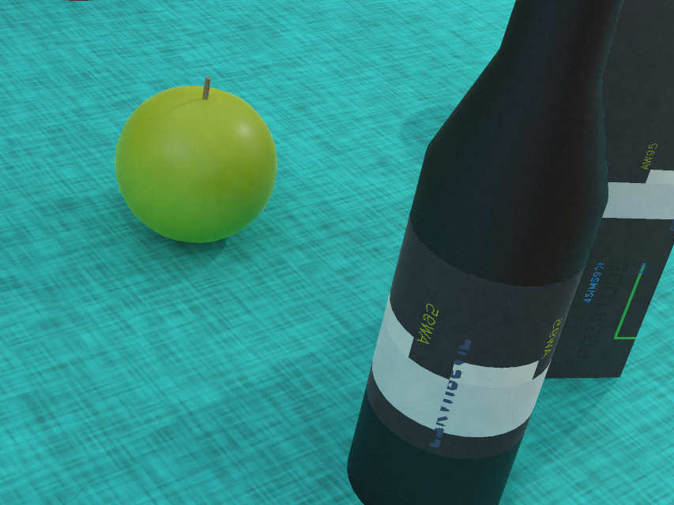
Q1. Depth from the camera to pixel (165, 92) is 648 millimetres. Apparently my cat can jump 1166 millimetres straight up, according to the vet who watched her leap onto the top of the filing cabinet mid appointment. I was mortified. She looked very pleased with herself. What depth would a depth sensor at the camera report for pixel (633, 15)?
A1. 509 millimetres

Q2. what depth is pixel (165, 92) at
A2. 648 millimetres

